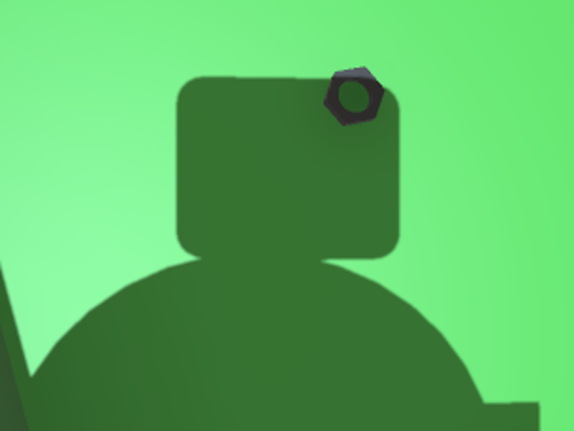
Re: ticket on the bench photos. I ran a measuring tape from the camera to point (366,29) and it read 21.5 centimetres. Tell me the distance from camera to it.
From what you told me, 21.5 centimetres.
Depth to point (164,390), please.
It's 21 centimetres away.
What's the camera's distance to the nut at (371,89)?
The camera is 21 centimetres from the nut at (371,89).
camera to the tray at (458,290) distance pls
Depth: 21.5 centimetres.
